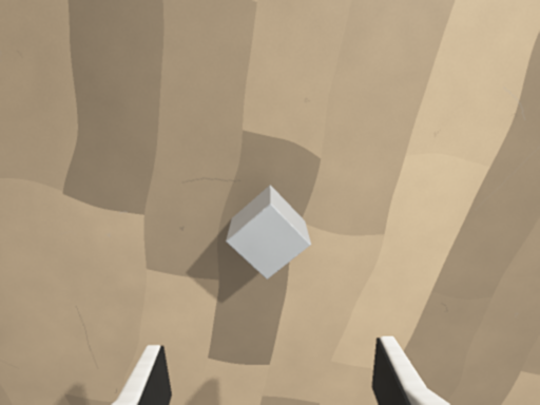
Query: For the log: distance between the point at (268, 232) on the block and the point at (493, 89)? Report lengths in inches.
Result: ~5.2 inches
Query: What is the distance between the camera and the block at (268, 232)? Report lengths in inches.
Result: Close to 6.1 inches.
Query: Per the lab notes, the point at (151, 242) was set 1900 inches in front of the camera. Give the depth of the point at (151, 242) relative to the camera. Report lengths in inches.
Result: About 7.5 inches, going by the photo. Is 1900 inches a typo?
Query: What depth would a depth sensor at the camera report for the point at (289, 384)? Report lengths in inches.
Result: The camera is 9 inches from the point at (289, 384).
